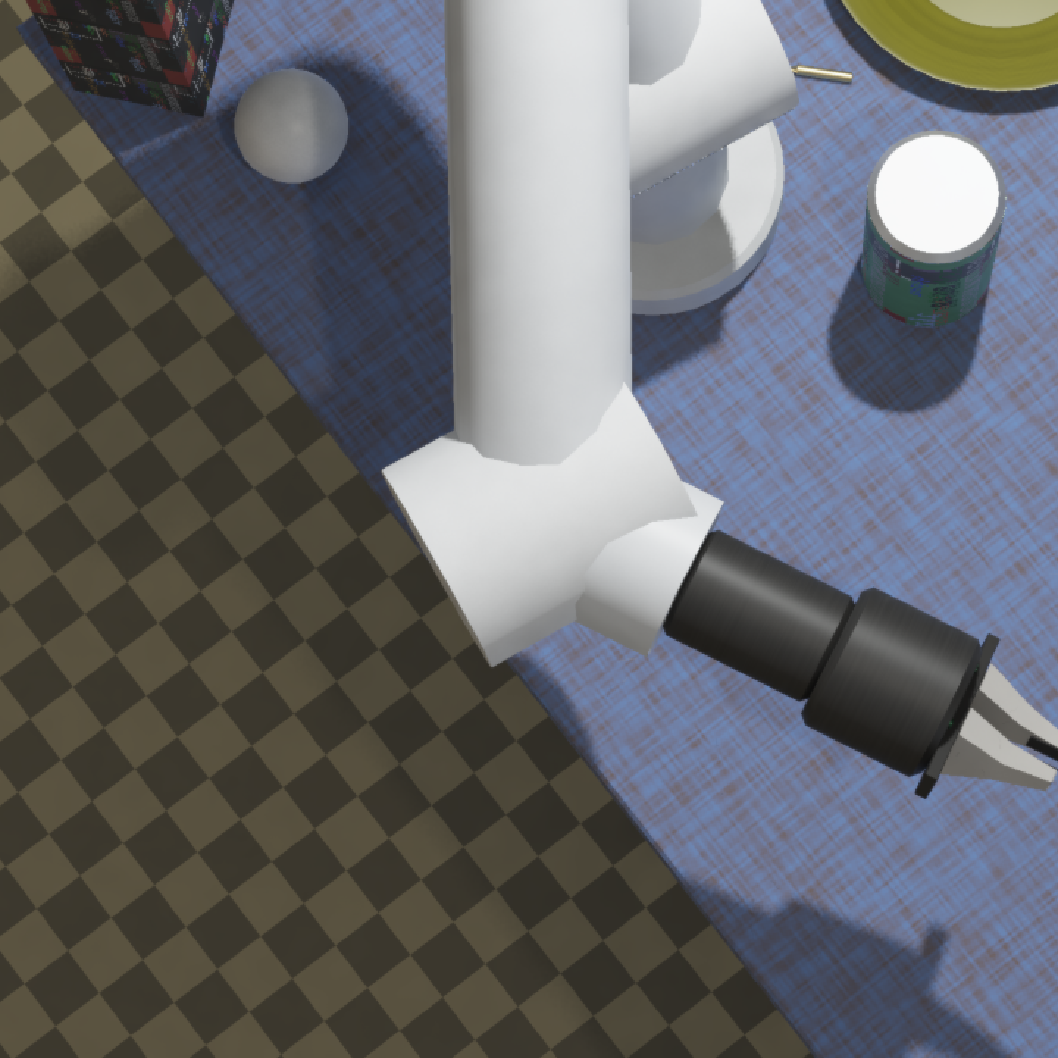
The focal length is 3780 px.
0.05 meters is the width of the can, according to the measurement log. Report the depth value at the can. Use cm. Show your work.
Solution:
Physical size = 5.0 cm (as stated)
Opposite edges: (866, 215), (997, 241)
Size in pixels = sqrt((997 - 866)^2 + (241 - 215)^2) = 134 px
Distance from the camera = focal length * physical size / size in pixels = 3780 * 5.0 / 134 = 141.0 cm
